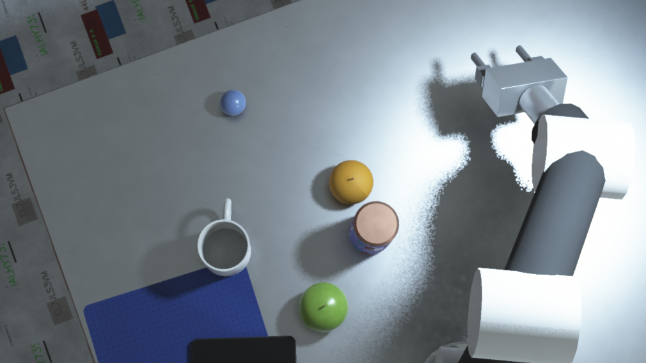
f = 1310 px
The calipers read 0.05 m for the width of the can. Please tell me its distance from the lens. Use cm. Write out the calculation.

Physical size: about 5.0 cm (given)
Endpoints: (353, 217), (394, 238)
Size in the image = sqrt((394 - 353)^2 + (238 - 217)^2) = 46 px
Distance from the camera = focal length * physical size / size in the image = 1310 * 5.0 / 46 = 142.4 cm
